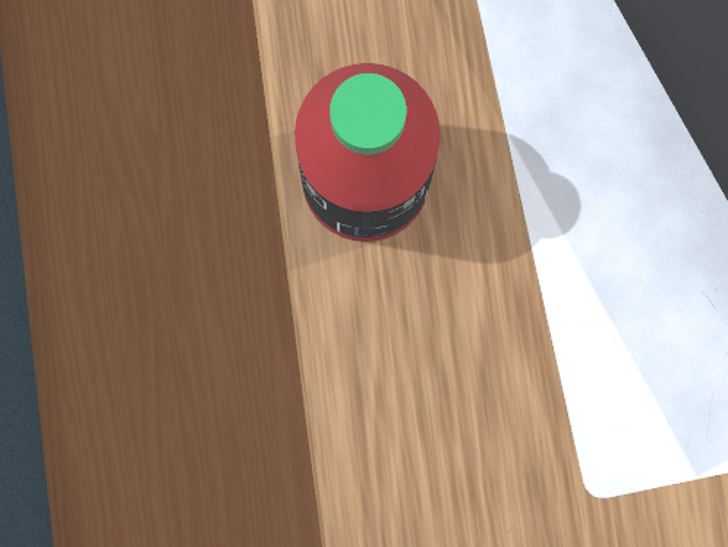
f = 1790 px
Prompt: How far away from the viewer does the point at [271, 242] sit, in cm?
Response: 159.1 centimetres.

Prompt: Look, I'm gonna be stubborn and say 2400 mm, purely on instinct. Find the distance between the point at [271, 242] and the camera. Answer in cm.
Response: 159.1 centimetres.

